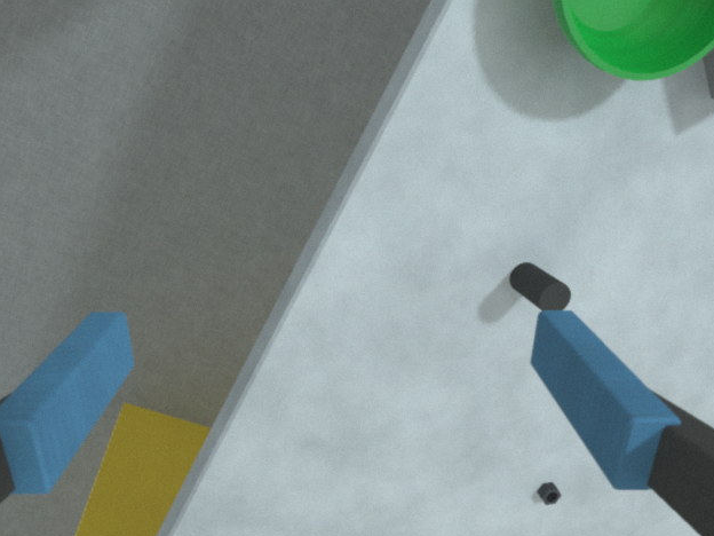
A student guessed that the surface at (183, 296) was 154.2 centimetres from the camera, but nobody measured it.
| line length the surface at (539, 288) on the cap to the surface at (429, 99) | 11.2 centimetres. |
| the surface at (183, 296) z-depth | 118.1 centimetres. |
